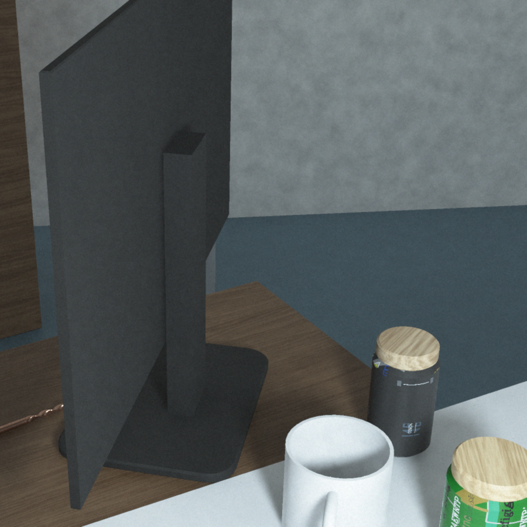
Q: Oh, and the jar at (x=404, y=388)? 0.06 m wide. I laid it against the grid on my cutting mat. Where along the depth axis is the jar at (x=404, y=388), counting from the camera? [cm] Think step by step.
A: True size ≈ 6.0 cm (as stated)
Endpoints: (369, 388), (436, 394)
Apparent size = √((436 − 369)² + (394 − 388)²) = 67 px
Focal length ≈ 1040 px
Depth = focal length × true size / apparent size = 1040 × 6.0 / 67 = 93.1 cm
